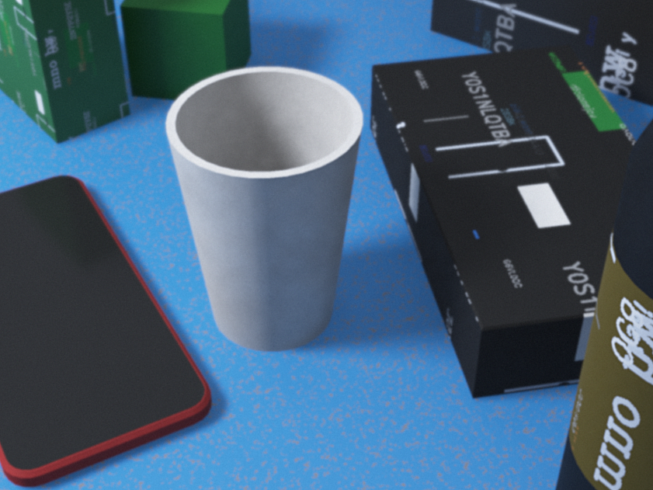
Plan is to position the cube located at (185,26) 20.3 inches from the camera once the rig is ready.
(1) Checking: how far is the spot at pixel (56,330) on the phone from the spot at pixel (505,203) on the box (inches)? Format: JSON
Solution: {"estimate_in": 6.9}
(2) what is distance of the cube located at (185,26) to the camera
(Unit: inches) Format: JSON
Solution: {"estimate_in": 20}
